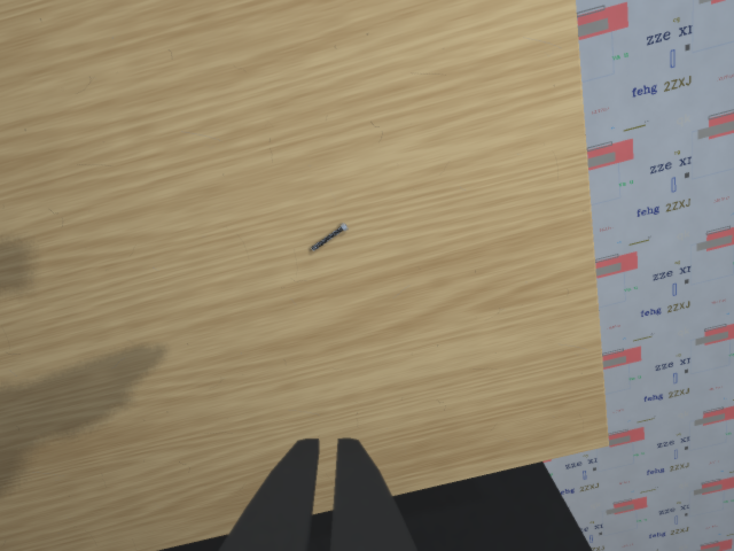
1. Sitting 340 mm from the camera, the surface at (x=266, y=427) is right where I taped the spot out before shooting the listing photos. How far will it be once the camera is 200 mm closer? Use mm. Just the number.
140
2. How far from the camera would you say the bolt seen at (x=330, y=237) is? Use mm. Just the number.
286
